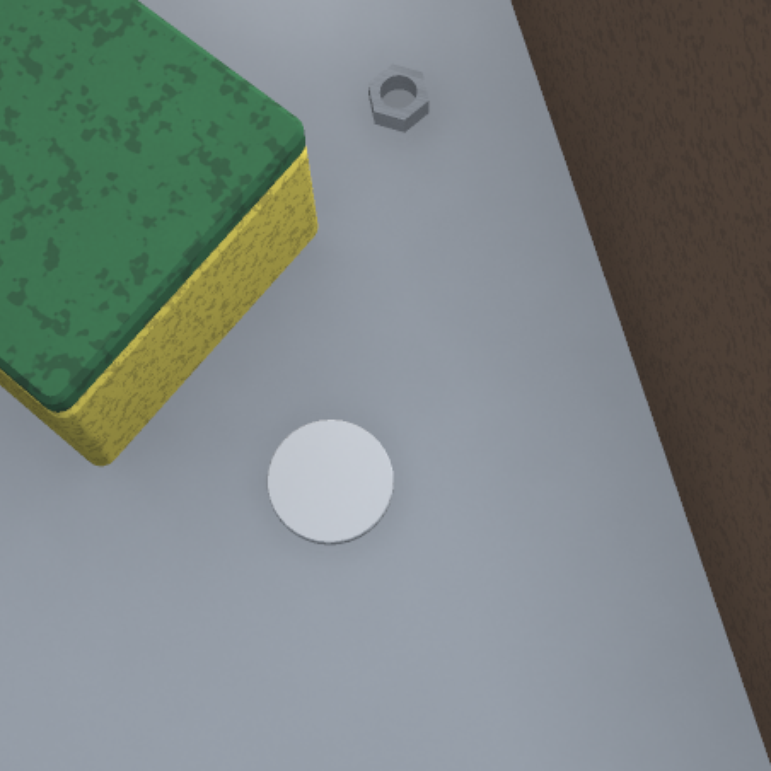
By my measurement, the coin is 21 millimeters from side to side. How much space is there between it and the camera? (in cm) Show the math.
True size = 2.1 cm (as stated)
Edge pixels: (286, 526), (374, 438)
Size in the image = √((374 - 286)² + (526 - 438)²) = 124 px
Focal length ≈ 1530 px
Distance = focal length · true size / size in the image = 1530 · 2.1 / 124 = 25.9 cm
